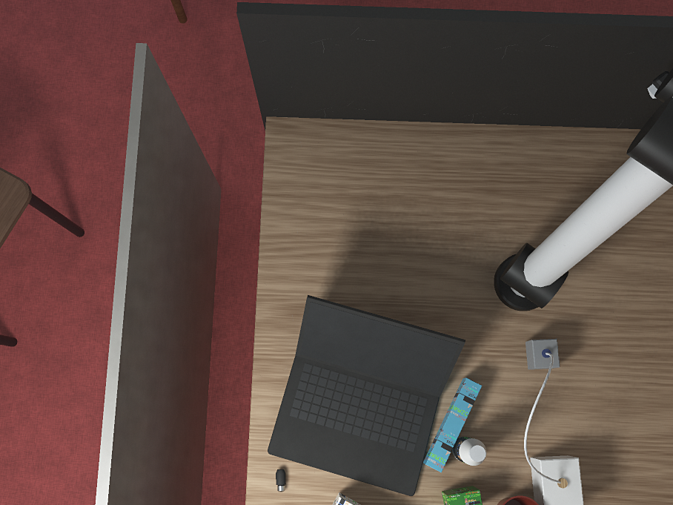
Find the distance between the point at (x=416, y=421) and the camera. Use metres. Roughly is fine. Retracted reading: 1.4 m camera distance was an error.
1.6
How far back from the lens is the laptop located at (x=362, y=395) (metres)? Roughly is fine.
1.61
